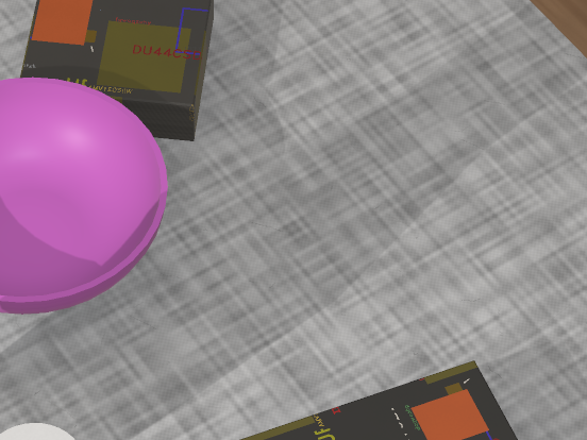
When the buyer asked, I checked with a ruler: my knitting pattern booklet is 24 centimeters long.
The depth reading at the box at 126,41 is 117.8 centimeters.
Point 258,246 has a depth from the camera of 114.5 centimeters.
